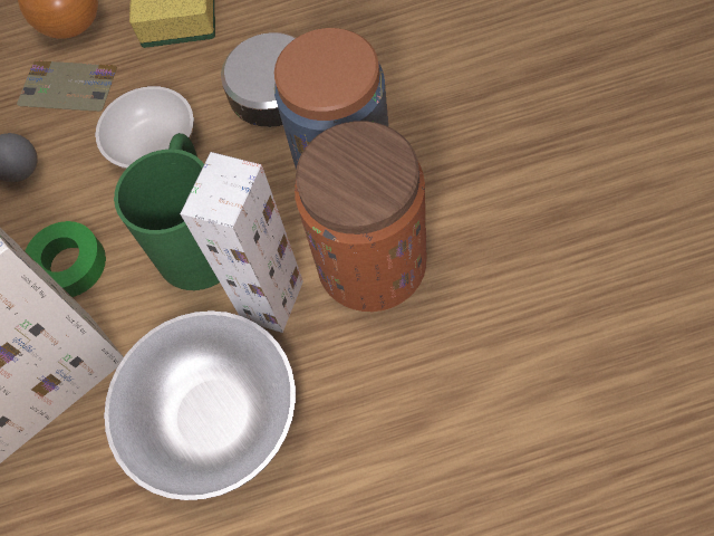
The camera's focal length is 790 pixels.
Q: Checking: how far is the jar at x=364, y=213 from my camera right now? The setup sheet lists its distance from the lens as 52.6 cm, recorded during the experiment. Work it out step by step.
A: Depth = 52.6 cm (from the question)
So the depth is 52.6 cm.
